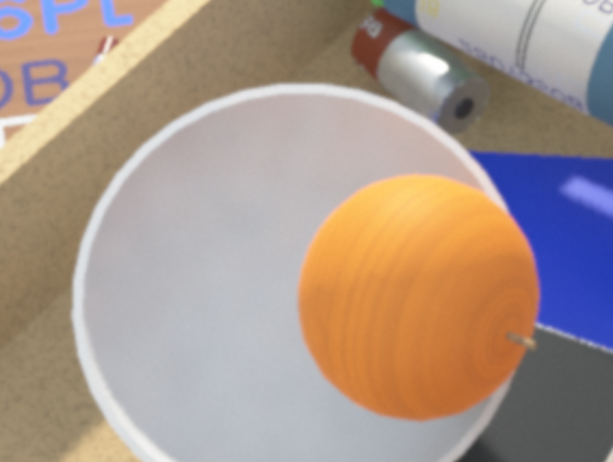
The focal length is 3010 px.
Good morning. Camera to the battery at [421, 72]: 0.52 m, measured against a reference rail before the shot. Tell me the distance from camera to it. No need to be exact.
0.52 m
